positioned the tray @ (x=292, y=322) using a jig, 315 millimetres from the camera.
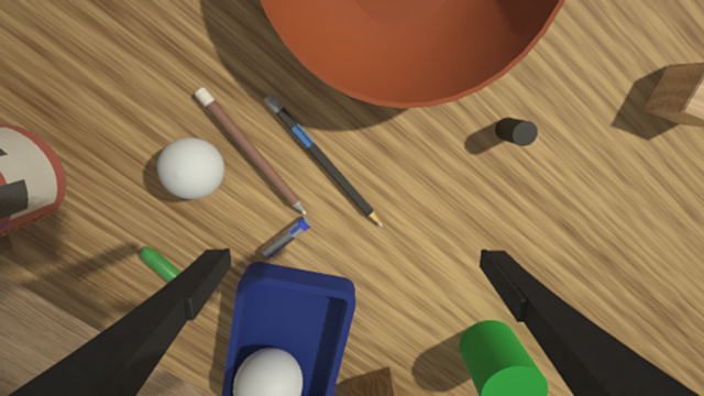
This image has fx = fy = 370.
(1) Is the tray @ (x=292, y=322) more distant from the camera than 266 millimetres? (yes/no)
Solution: Yes
